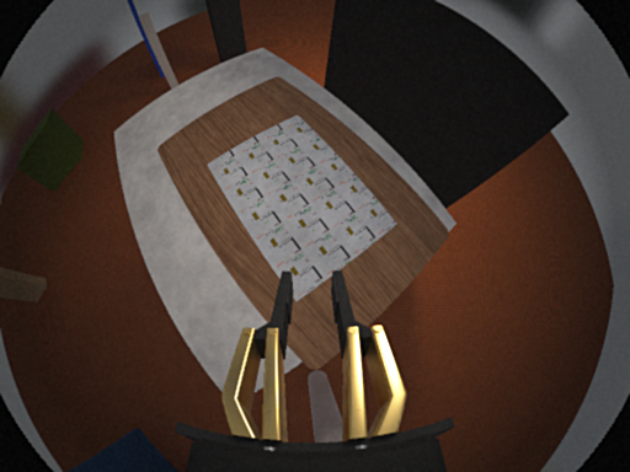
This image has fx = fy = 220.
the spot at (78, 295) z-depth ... 83.1cm
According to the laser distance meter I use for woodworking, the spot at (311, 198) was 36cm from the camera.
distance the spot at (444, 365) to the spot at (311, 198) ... 119.7cm
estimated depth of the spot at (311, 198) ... 36cm
